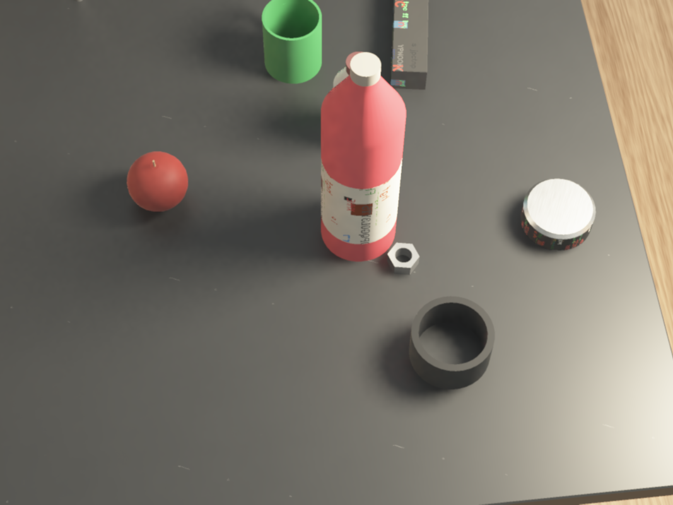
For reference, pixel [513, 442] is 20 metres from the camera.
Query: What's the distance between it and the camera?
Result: About 1.41 metres, going by the photo. Is 20 metres a typo?
